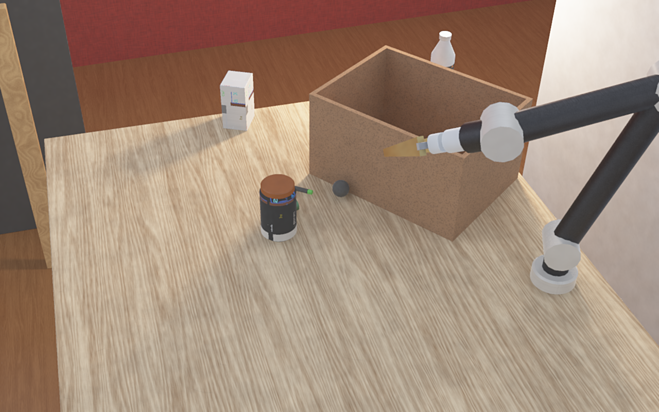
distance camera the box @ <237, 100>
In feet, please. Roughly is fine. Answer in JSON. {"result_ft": 7}
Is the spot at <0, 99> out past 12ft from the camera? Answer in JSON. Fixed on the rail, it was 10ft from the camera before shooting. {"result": false}
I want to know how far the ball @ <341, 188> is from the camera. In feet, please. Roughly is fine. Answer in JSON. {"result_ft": 7}
